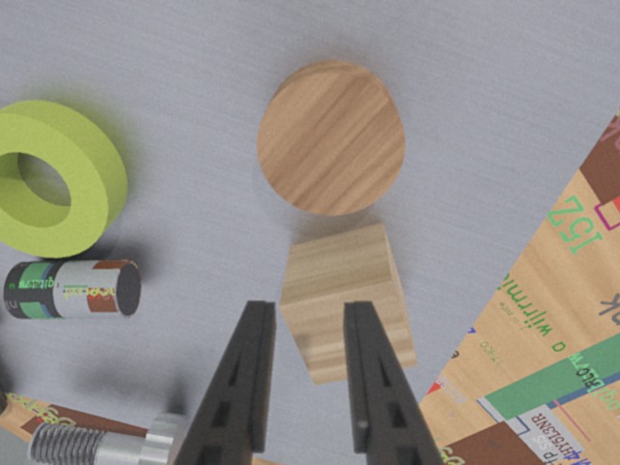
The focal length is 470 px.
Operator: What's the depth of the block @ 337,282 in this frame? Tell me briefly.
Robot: Close to 17.3 centimetres.
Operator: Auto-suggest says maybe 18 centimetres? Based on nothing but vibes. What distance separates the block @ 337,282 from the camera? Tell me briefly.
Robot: Roughly 17.3 centimetres from the viewpoint.
